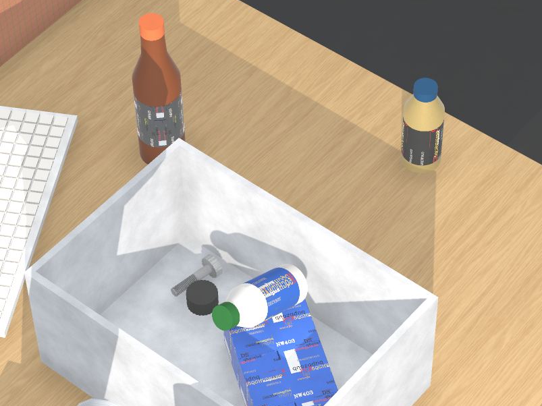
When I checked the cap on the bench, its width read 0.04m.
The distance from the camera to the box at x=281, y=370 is 2.28m.
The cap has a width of 0.04m.
